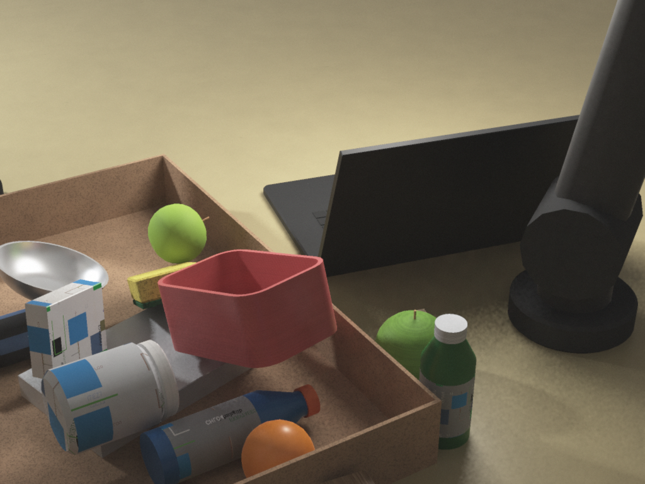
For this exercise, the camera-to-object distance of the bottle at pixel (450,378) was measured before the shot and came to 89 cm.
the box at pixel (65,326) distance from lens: 94 cm
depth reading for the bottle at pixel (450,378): 89 cm
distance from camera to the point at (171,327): 97 cm
